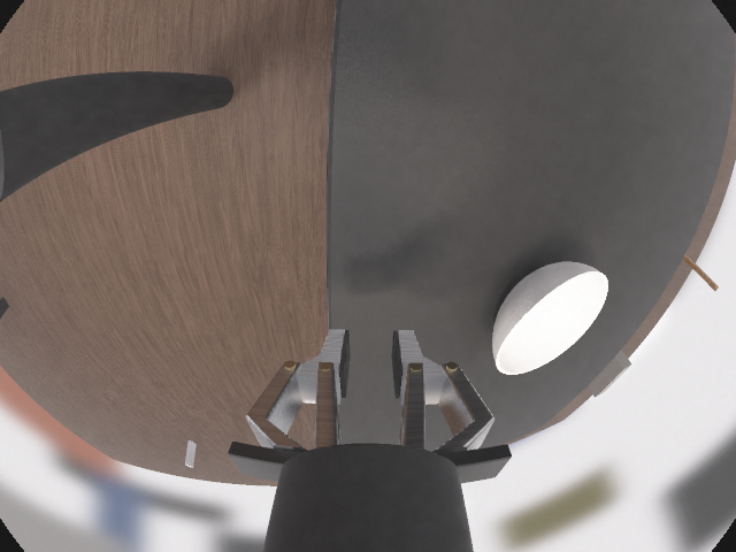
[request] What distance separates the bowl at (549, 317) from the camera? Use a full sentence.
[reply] Measured from the camera, the bowl at (549, 317) is 23.6 cm away.
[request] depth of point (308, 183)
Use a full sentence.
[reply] Point (308, 183) sits 73.3 cm from the camera.
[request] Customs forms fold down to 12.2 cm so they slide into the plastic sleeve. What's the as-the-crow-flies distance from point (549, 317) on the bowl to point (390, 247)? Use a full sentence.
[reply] The vector from point (549, 317) on the bowl to point (390, 247) has a length of 19.4 cm.
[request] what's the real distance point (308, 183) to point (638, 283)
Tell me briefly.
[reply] Straight-line distance, point (308, 183) to point (638, 283): 79.1 cm.
